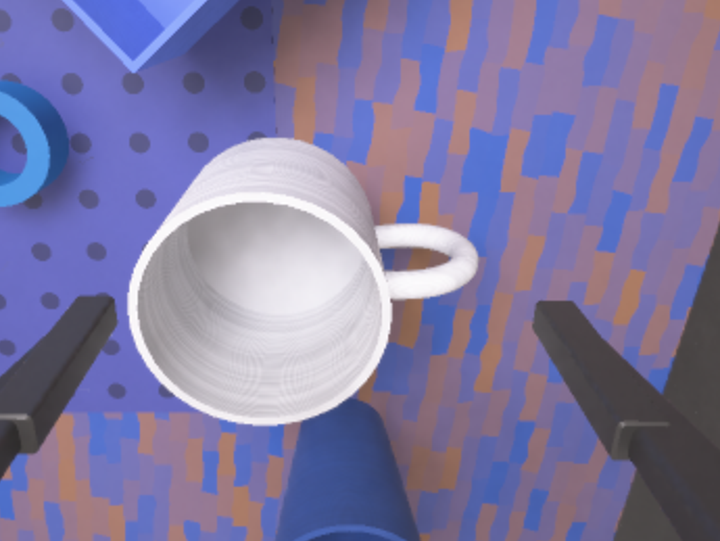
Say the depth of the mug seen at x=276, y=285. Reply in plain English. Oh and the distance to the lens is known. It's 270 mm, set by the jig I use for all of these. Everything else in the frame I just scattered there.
The distance from the camera to the mug seen at x=276, y=285 is 270 mm.

